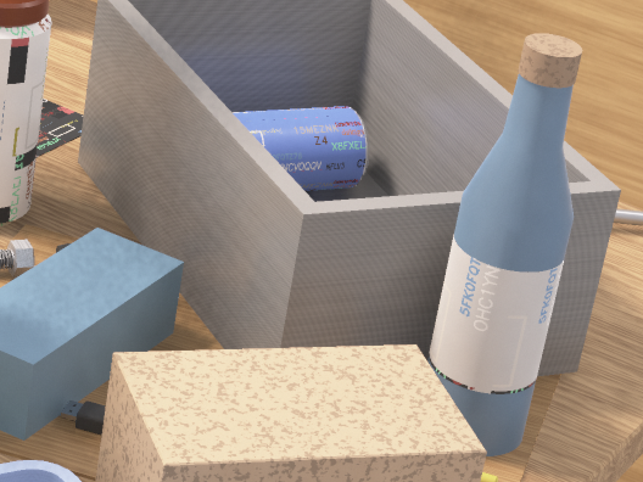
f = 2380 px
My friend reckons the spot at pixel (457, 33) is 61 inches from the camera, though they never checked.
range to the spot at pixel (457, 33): 72 inches
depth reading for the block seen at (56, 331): 49 inches
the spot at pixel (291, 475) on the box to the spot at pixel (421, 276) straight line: 9 inches
